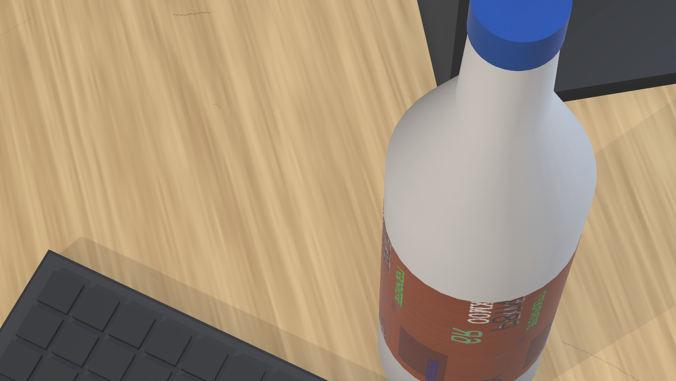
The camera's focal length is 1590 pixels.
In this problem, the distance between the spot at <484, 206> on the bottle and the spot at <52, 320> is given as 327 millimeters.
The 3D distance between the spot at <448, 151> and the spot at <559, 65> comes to 330 millimeters.
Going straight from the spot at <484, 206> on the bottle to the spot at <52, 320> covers 327 millimeters.
